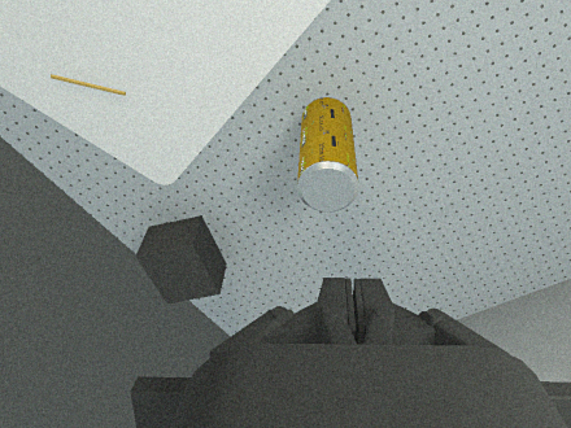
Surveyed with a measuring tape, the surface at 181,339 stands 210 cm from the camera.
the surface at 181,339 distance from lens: 210 cm
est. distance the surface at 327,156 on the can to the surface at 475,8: 19.6 cm
